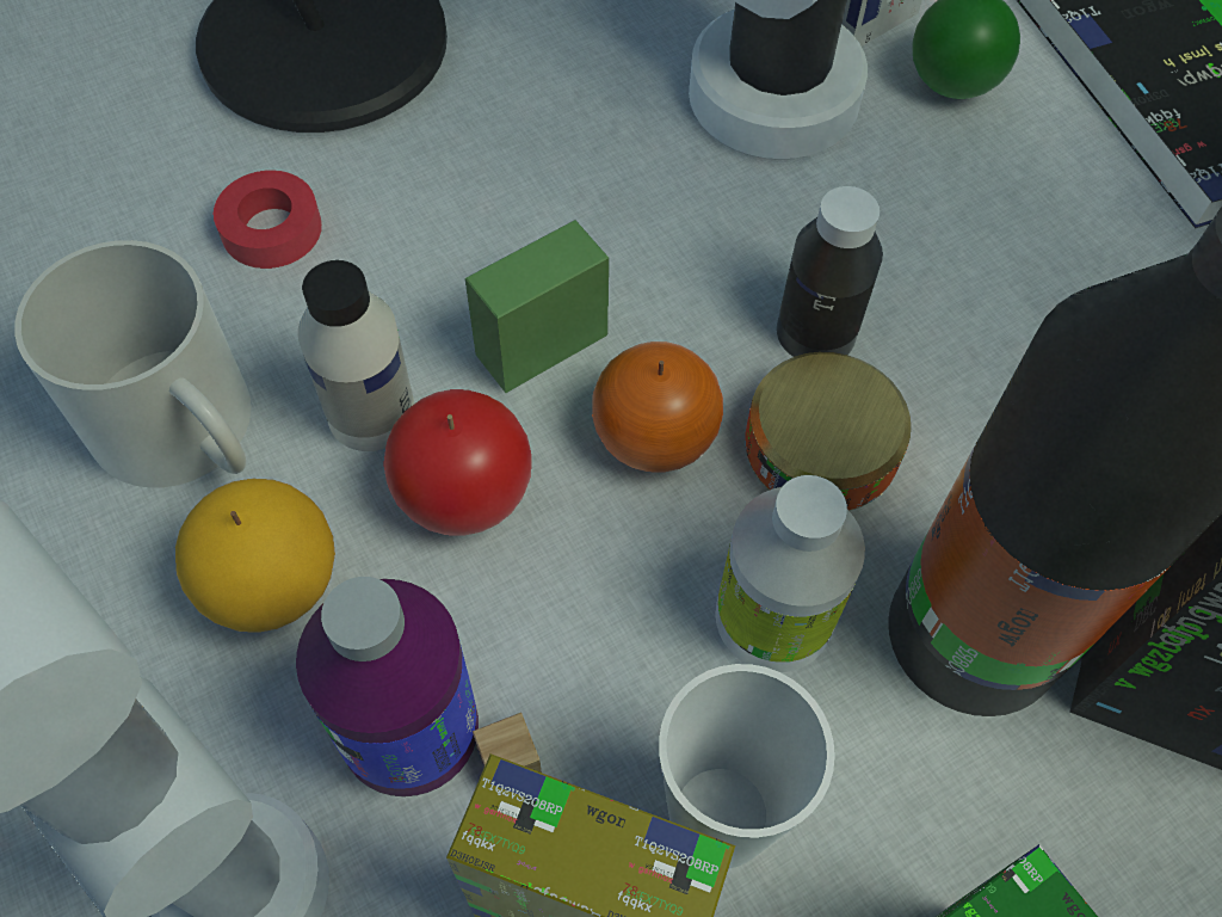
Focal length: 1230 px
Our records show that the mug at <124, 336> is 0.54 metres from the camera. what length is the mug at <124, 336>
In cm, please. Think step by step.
Depth = 54.0 cm (given)
Edge pixels: (80, 250), (184, 482)
Size in the image = sqrt((184 - 80)**2 + (482 - 250)**2) = 254 px
Real size = depth * size in the image / focal length = 54.0 * 254 / 1230 = 11.2 cm
